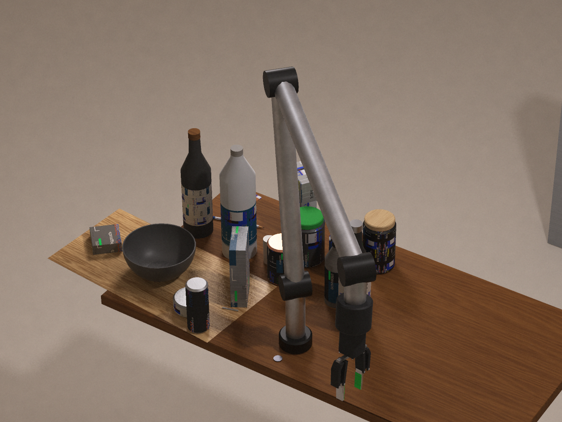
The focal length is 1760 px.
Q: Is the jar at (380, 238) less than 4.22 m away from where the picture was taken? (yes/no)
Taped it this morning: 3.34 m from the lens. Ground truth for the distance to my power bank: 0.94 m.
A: yes
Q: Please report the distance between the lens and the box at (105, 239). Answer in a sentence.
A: Along the camera's viewing axis, the box at (105, 239) is 3.45 m out.
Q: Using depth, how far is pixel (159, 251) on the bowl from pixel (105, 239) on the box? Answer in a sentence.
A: Going straight from pixel (159, 251) on the bowl to pixel (105, 239) on the box covers 0.11 m.
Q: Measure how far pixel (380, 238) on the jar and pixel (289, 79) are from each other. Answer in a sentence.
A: The Euclidean distance from pixel (380, 238) on the jar to pixel (289, 79) measures 0.49 m.
